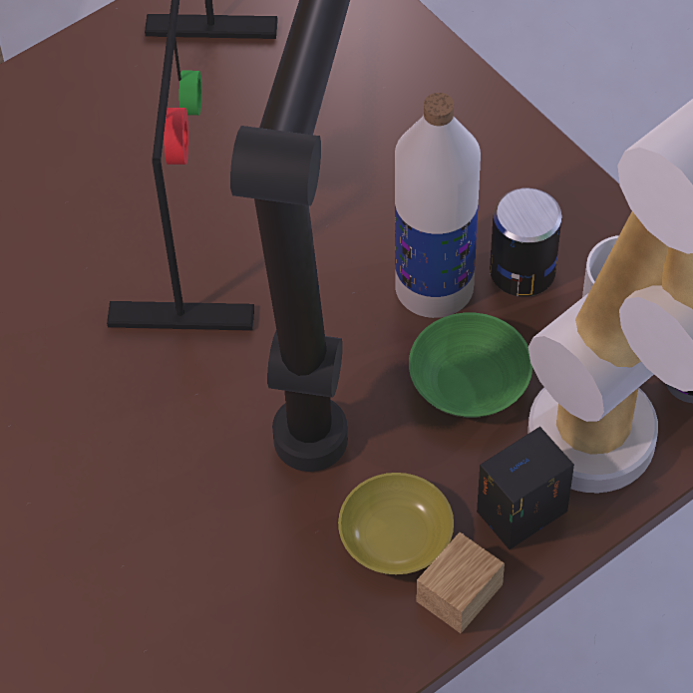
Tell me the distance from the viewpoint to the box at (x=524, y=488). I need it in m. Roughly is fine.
2
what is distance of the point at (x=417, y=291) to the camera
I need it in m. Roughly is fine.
2.2
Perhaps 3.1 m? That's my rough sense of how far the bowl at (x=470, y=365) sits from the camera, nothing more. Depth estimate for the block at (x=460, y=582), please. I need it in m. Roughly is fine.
2
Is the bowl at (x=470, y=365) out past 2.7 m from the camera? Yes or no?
No.
